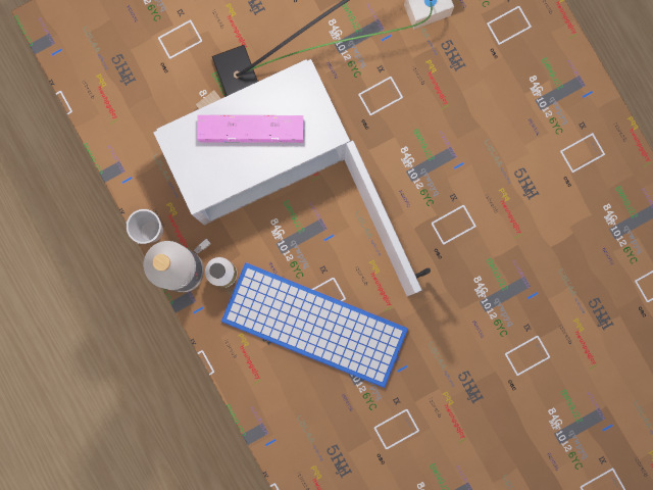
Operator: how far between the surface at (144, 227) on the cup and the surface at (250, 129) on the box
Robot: around 0.38 m
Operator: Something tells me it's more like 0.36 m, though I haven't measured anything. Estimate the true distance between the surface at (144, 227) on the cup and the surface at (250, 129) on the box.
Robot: around 0.38 m
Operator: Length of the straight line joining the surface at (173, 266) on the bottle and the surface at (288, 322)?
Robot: around 0.34 m
